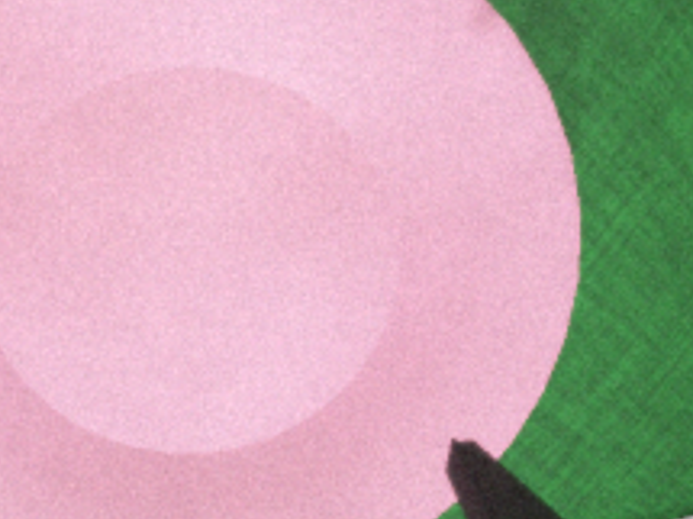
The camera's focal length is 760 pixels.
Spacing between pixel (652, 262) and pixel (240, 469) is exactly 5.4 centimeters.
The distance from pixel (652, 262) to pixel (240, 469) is 5.4 centimeters.
